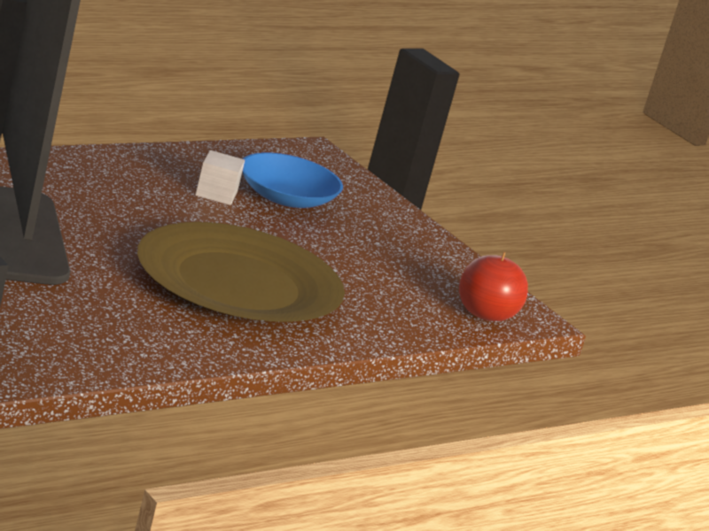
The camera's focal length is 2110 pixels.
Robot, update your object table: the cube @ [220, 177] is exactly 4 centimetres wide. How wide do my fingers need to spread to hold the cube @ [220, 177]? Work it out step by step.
Actual size ≈ 4.0 cm (your figure)
No estimate is needed, so the answer is 4.0 cm.
